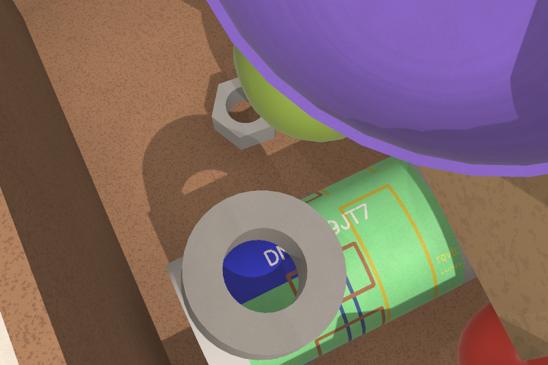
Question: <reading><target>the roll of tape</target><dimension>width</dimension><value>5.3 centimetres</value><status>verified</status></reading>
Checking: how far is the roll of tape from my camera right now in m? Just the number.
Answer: 0.251

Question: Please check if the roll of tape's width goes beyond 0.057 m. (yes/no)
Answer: no

